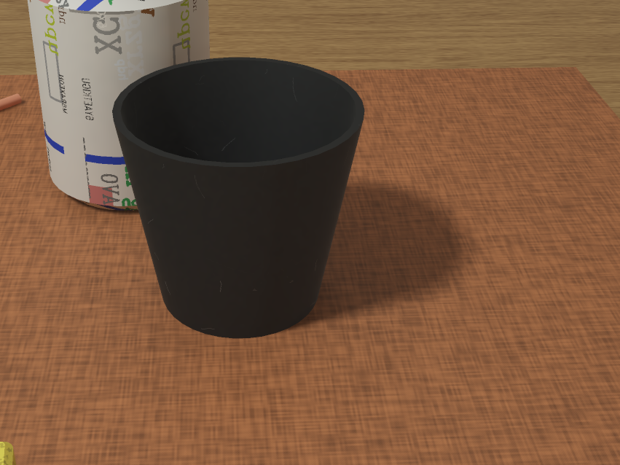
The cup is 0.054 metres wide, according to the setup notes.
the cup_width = 0.054 metres.
